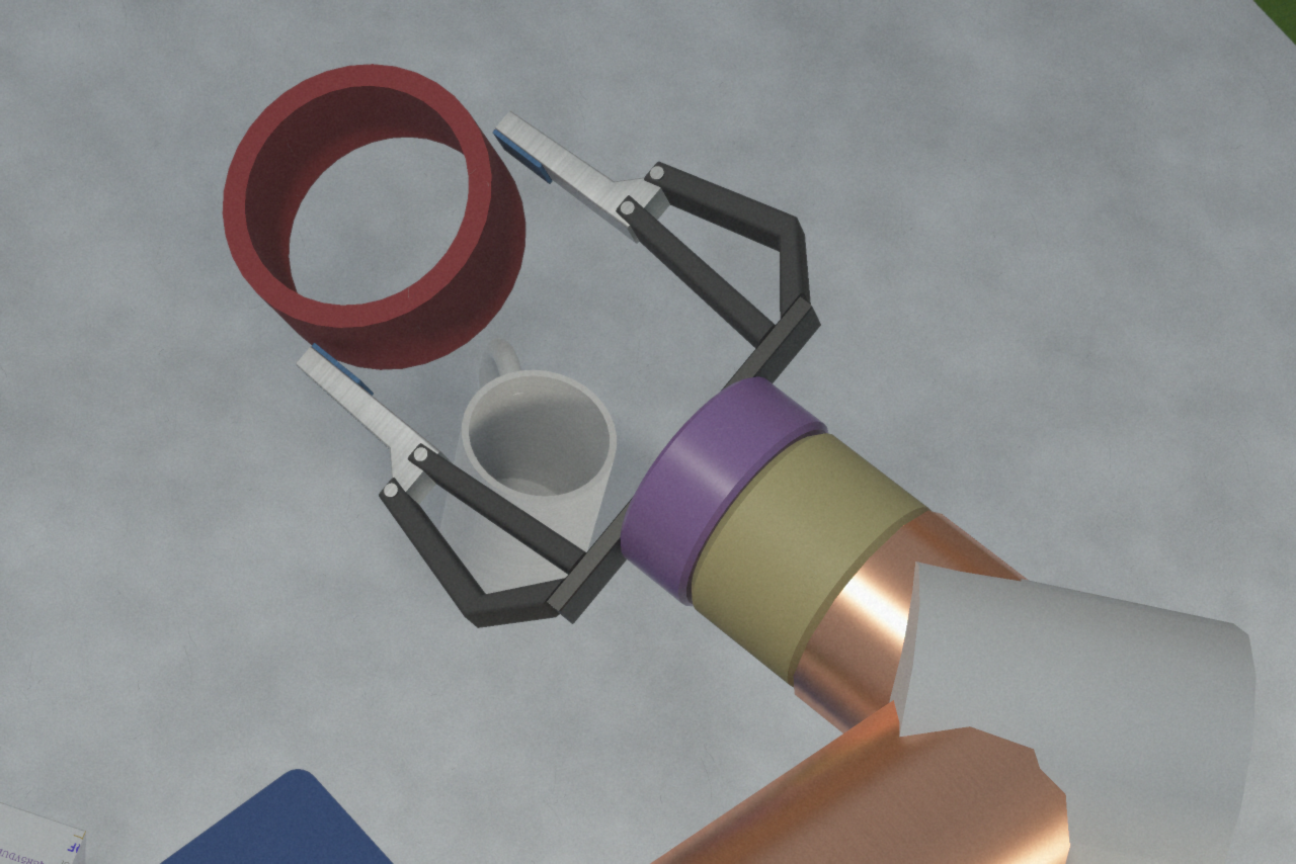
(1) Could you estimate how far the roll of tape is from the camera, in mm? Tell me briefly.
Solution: Around 1072 millimetres.
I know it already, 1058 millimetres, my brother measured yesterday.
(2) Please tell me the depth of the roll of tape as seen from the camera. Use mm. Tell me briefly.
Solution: The answer is 1058 millimetres.
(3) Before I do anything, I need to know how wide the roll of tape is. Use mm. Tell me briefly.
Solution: 88 millimetres wide.
